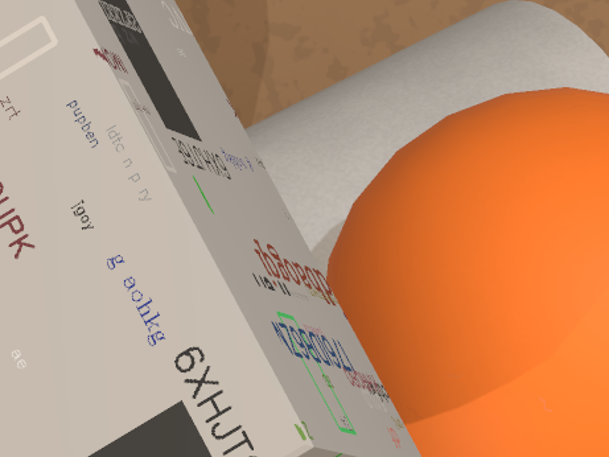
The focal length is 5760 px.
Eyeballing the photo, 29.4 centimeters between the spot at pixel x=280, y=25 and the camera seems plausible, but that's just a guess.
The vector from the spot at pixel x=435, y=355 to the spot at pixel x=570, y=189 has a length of 3.2 centimeters.
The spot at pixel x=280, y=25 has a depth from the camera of 100.8 centimeters.
